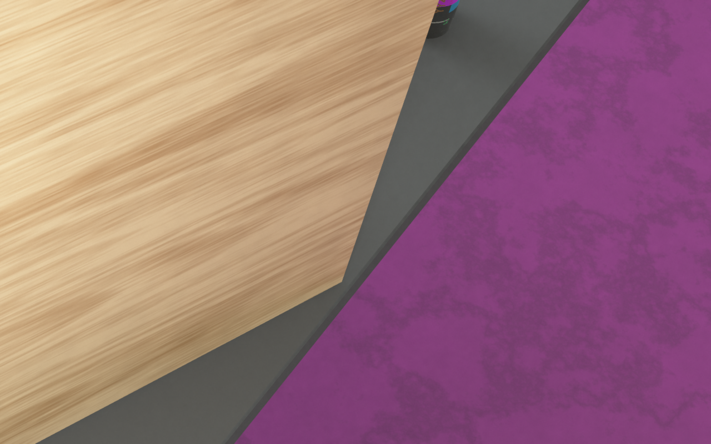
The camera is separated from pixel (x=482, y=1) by 6 ft.
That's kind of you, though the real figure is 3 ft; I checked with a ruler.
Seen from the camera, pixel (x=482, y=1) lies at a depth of 3 ft.
